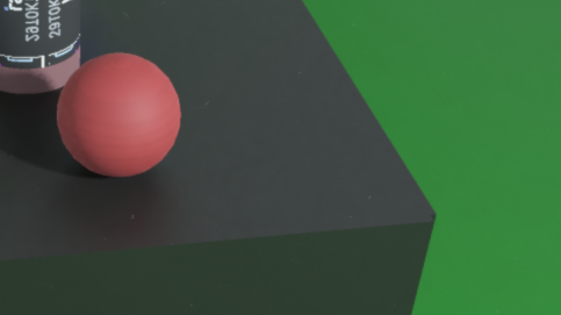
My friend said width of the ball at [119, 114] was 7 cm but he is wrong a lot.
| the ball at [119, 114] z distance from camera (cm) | 48 |
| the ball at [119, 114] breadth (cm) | 5 |
